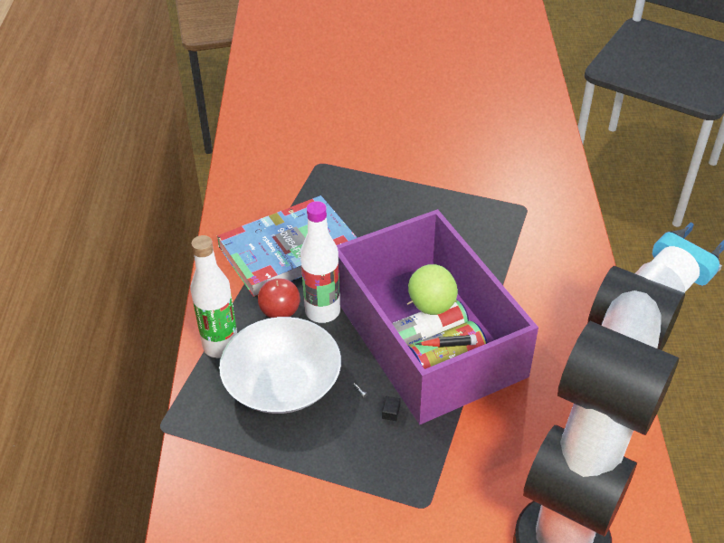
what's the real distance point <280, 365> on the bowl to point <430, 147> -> 24.8 inches
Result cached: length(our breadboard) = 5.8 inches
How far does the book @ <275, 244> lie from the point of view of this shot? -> 65.4 inches
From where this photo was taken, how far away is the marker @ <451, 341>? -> 56.3 inches
